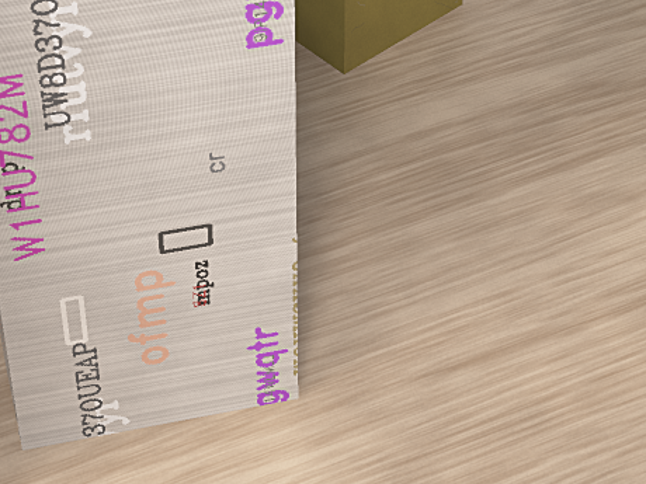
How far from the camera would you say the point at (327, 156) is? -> It's about 732 mm away.
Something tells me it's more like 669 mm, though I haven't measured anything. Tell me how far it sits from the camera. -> About 732 mm.
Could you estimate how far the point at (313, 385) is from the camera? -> It's 655 mm away.
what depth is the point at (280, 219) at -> The camera is 594 mm from the point at (280, 219).
